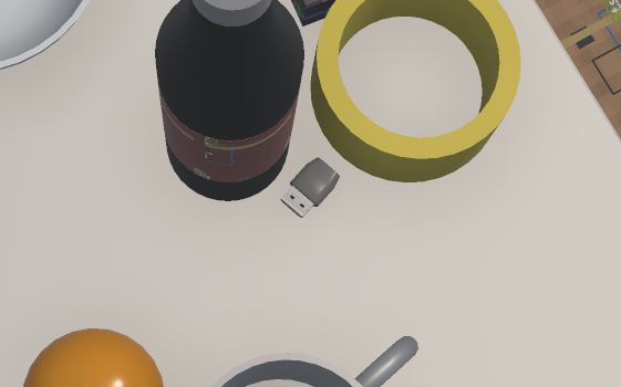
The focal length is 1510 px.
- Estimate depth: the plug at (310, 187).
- Somewhere near 73.2 cm.
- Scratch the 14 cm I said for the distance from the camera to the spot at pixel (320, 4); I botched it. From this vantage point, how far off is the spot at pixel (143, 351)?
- 68 cm.
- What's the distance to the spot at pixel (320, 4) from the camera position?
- I'd say 73.7 cm.
